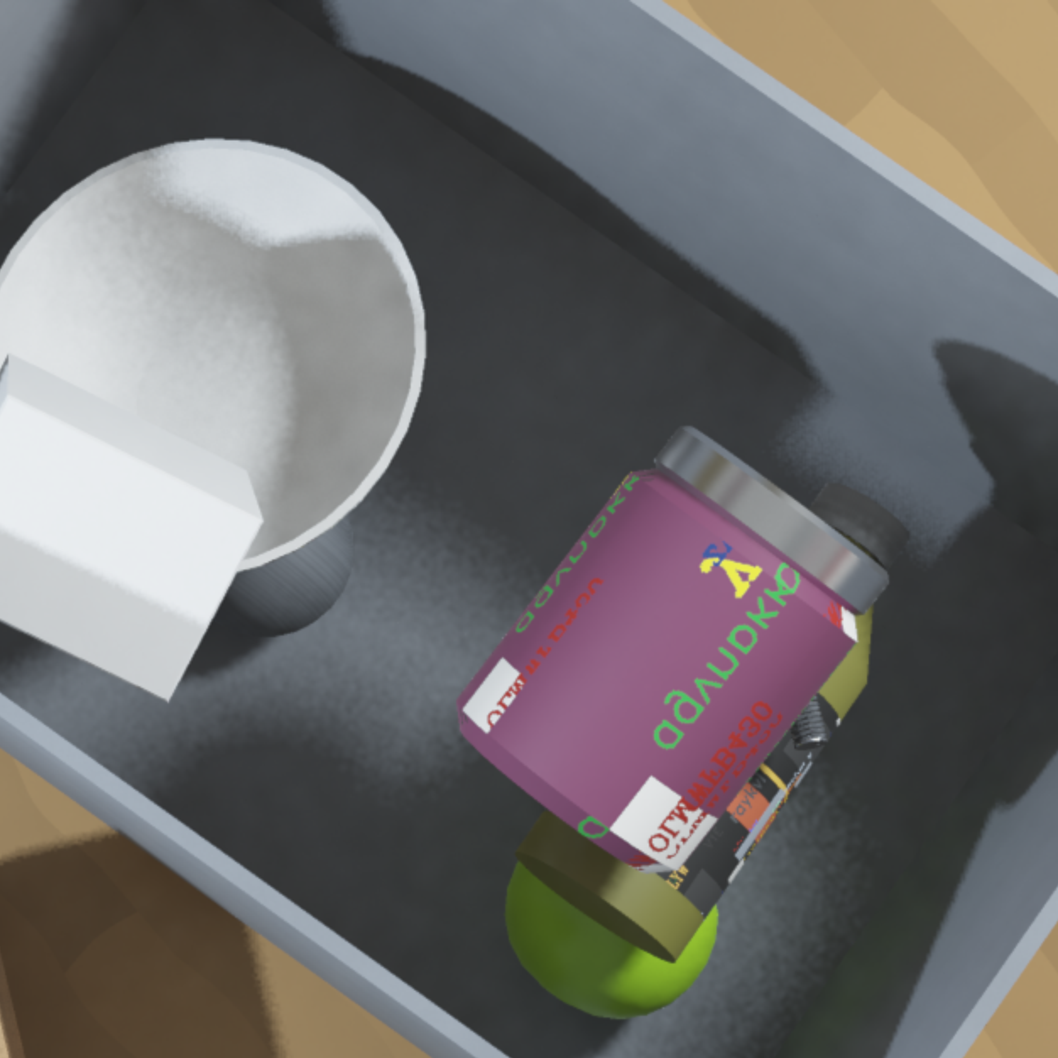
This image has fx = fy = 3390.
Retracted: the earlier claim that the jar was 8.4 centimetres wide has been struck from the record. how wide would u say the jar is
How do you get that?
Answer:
Distance from the camera ≈ 90.9 cm
Edges: (549, 810), (789, 497)
Span in pixels = √((789 − 549)² + (810 − 497)²) = 394 px
Real span = distance from the camera × span in pixels / focal length = 90.9 × 394 / 3390 = 10.6 cm
